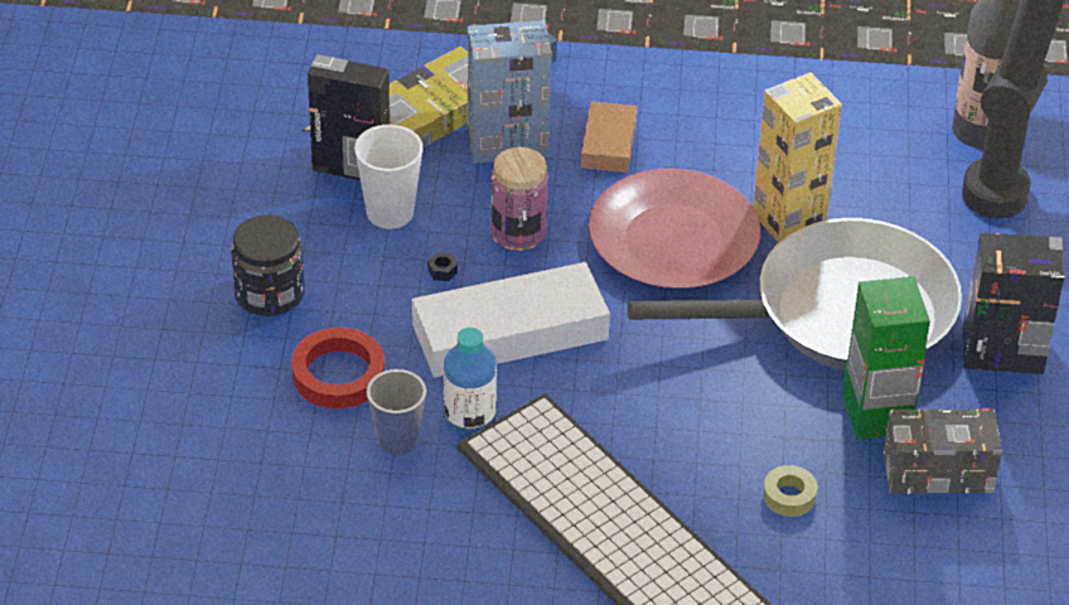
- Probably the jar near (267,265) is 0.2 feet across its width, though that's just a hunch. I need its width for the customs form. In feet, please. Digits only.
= 0.3
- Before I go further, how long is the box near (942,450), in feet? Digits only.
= 0.4
